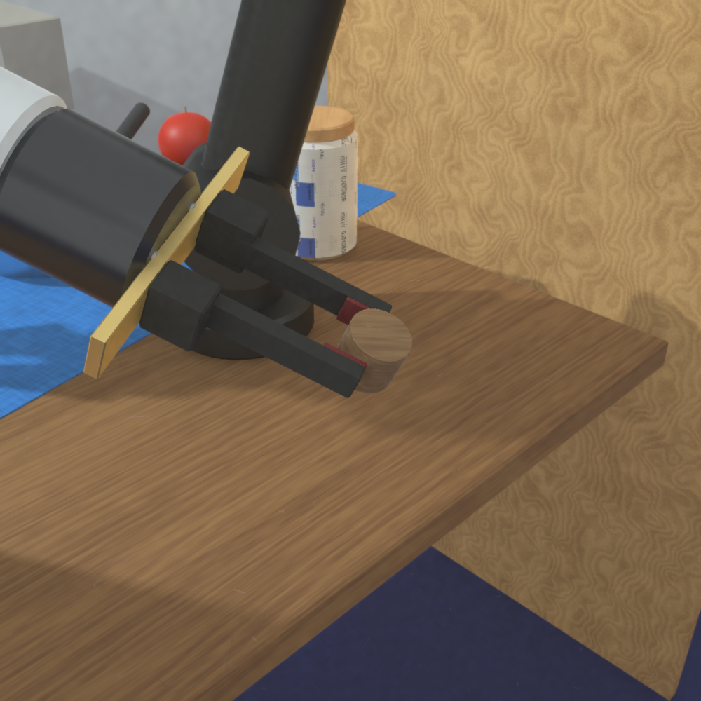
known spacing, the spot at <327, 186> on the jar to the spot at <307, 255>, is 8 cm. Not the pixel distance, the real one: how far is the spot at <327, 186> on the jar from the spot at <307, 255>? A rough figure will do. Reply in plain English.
Straight-line distance, the spot at <327, 186> on the jar to the spot at <307, 255>: 8 cm.
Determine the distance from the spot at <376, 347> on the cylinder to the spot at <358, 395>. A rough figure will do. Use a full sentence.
A straight line from the spot at <376, 347> on the cylinder to the spot at <358, 395> would be 39 cm long.
